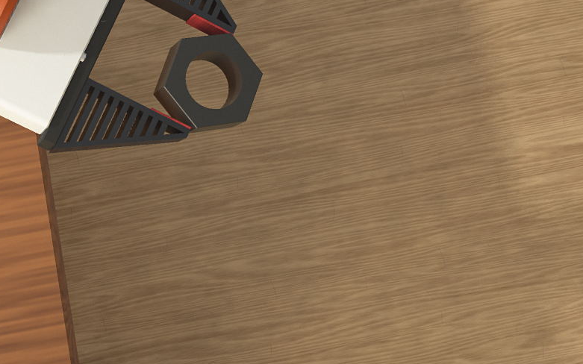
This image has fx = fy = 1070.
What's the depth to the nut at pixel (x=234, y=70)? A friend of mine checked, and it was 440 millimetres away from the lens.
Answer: 440 millimetres
